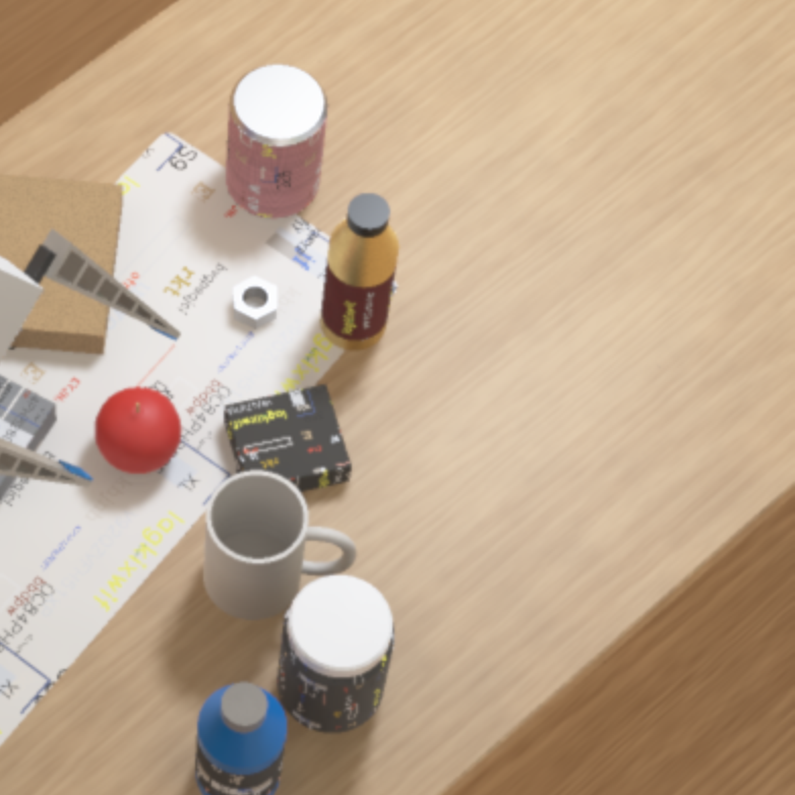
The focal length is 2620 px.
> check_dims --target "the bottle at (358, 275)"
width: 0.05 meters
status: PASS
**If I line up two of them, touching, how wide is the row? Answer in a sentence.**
It works out to 0.1 meters.

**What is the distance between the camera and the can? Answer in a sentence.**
The range from the camera to the can is 1.95 meters.

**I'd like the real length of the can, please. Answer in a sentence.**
The longest visible dimension of the can is 0.12 meters.

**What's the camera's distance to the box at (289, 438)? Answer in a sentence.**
The z-distance from the camera to the box at (289, 438) is 1.92 meters.

